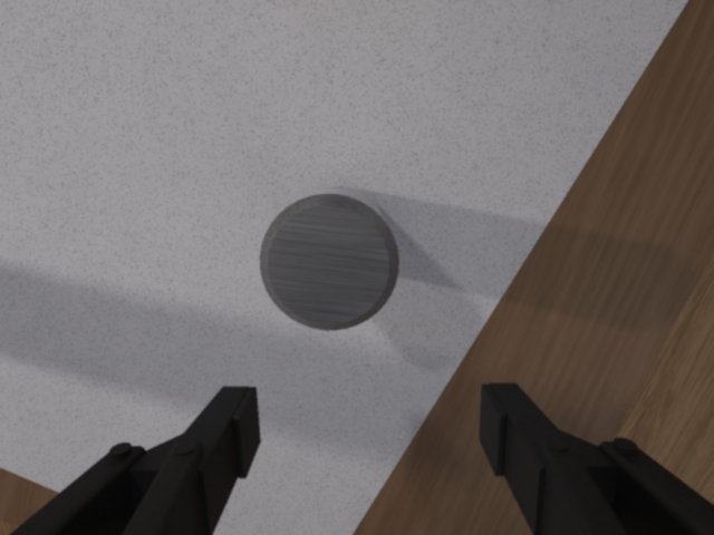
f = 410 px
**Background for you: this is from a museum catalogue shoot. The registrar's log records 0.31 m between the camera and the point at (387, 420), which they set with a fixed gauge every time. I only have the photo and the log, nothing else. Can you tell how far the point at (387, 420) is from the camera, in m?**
0.31 m

